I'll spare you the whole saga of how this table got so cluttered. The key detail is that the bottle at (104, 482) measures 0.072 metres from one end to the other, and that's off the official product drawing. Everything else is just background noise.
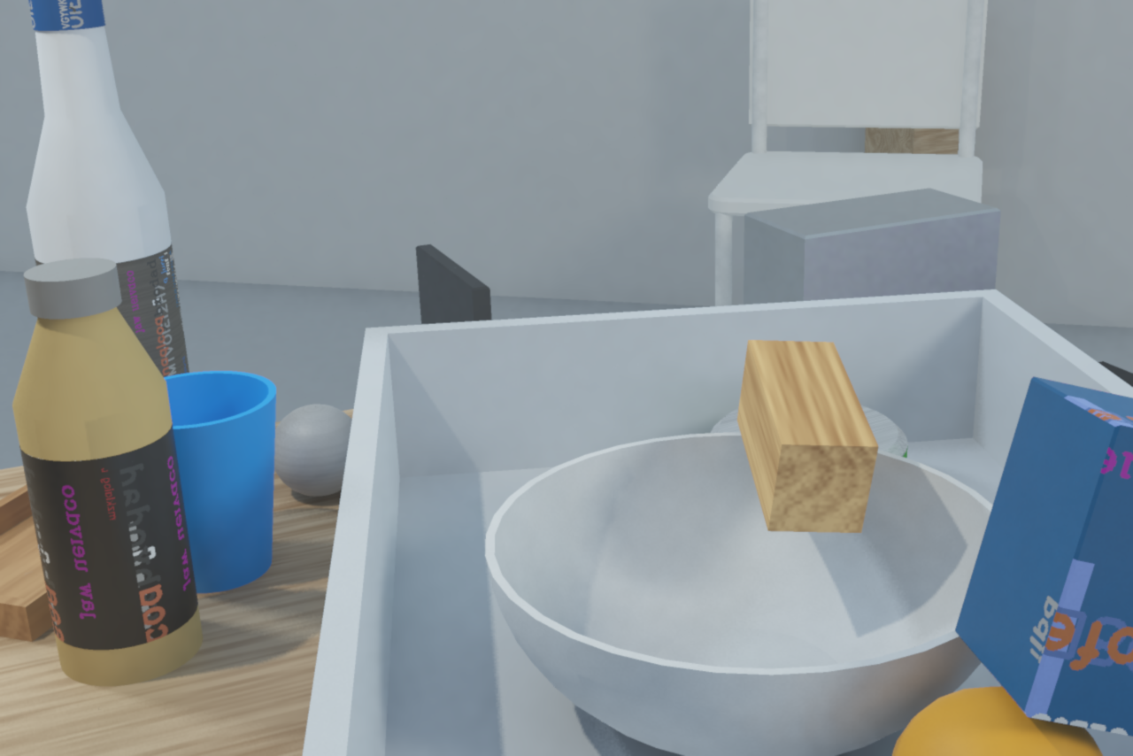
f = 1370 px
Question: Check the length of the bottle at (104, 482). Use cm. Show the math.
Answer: Physical size = 7.2 cm (given)
There's nothing to calculate: the length is 7.2 cm.
